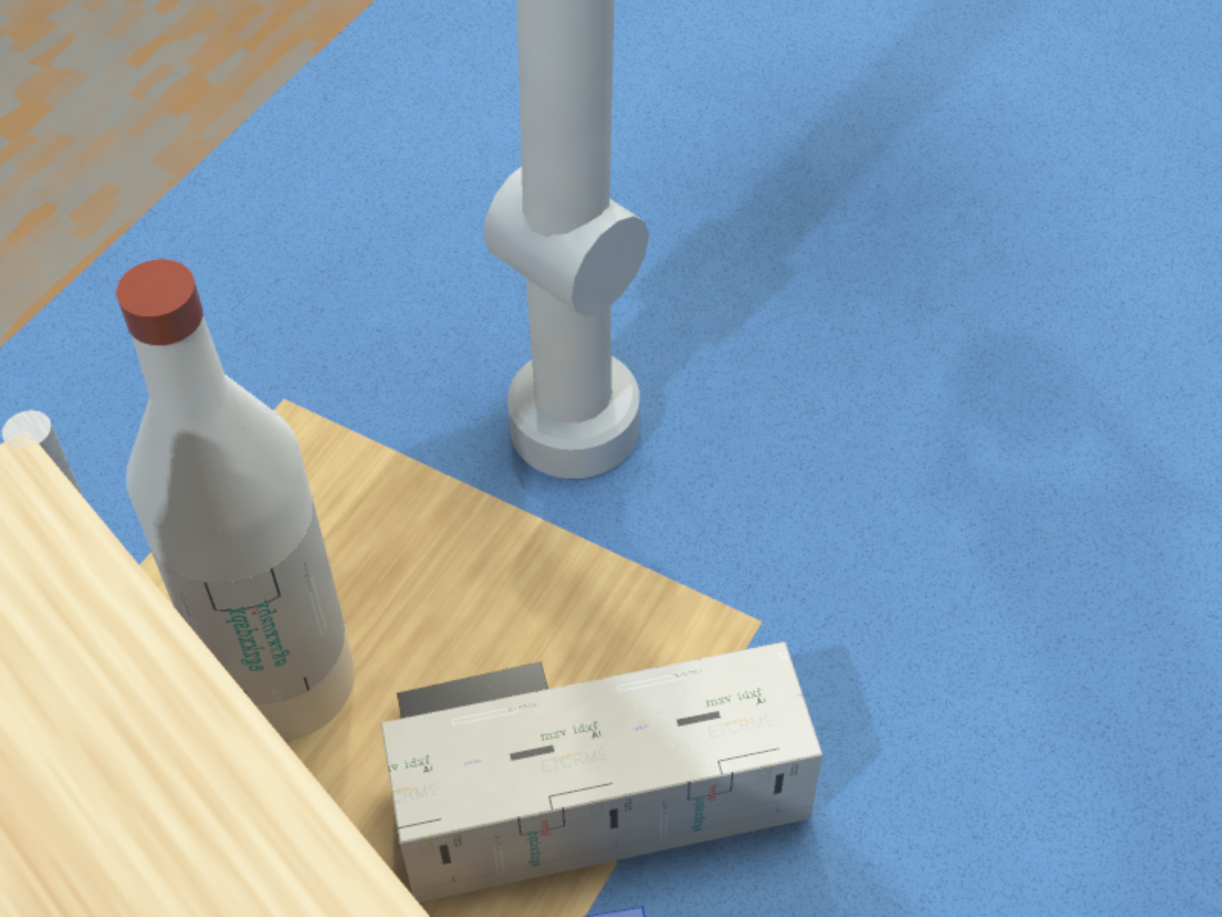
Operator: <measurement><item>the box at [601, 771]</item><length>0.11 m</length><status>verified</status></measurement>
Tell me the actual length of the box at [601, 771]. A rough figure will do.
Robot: The longest visible dimension of the box at [601, 771] is 0.11 m.
